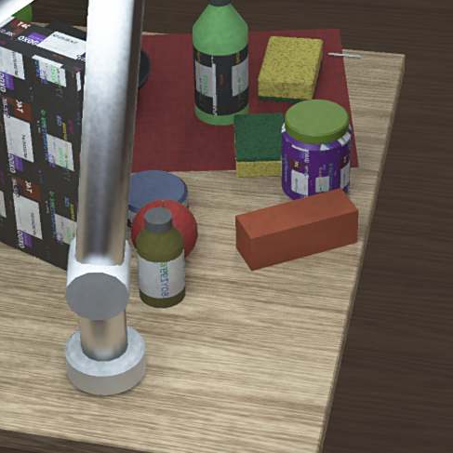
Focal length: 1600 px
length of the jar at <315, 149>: 0.11 metres.
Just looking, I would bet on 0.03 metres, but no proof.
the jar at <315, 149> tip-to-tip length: 0.11 metres.
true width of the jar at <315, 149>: 0.08 metres.
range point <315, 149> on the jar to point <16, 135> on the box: 0.35 metres.
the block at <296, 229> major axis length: 0.14 metres.
